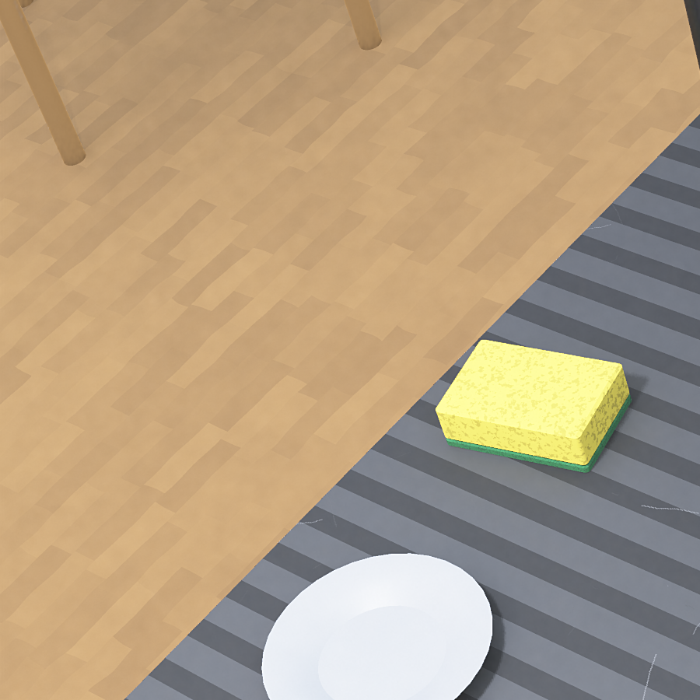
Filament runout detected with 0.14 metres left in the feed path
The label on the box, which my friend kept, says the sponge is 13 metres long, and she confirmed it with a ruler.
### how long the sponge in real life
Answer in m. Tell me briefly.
13 metres can't be right. It looks like about 0.11 metres.

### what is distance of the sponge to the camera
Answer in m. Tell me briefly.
The sponge sits about 1.64 metres away.

